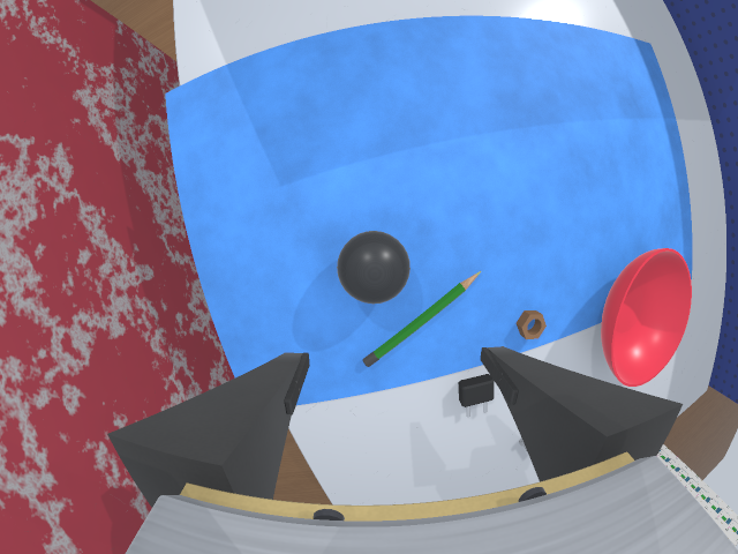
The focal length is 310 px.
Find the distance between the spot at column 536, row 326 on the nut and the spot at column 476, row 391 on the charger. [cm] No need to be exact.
9 centimetres
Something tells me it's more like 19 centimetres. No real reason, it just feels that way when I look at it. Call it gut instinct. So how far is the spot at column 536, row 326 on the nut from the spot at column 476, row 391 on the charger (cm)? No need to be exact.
9 centimetres
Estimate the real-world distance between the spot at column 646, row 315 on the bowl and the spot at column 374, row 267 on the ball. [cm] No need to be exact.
36 centimetres
